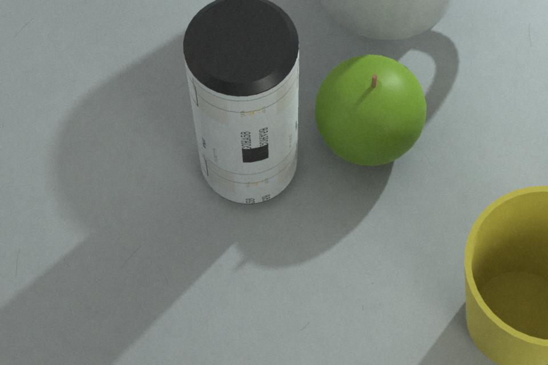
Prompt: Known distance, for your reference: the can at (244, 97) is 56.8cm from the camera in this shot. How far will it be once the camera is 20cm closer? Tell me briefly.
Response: It works out to 36.8cm.

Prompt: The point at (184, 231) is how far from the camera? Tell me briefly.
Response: Depth: 68.3cm.

